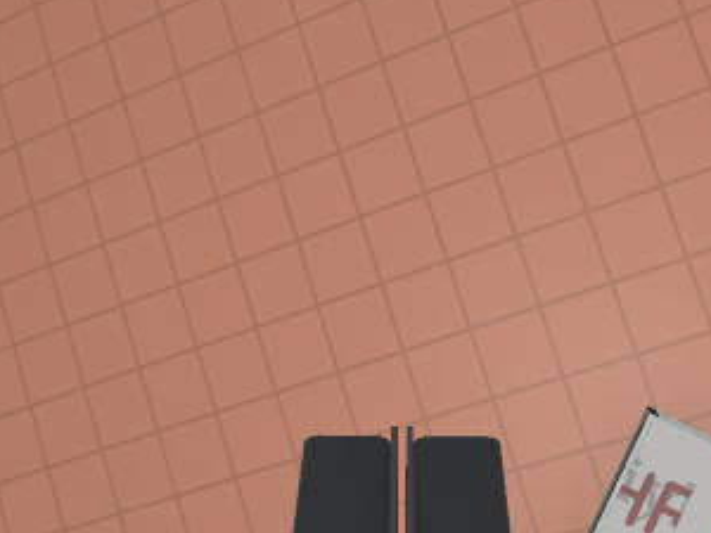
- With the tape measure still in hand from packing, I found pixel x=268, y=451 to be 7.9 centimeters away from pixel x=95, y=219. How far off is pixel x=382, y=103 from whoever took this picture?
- 22.1 centimeters
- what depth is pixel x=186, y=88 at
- 23.6 centimeters
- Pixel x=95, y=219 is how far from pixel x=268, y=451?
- 7.9 centimeters
